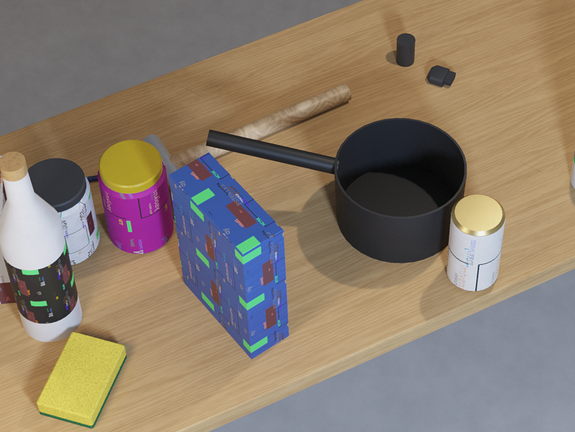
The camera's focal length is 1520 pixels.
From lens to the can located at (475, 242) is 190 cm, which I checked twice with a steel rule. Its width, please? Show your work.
Depth = 190.0 cm (your figure)
Edges: (449, 239), (501, 246)
Apparent size = √((501 − 449)² + (246 − 239)²) = 52 px
Physical size = depth × apparent size ÷ focal length = 190.0 × 52 ÷ 1520 = 6.5 cm
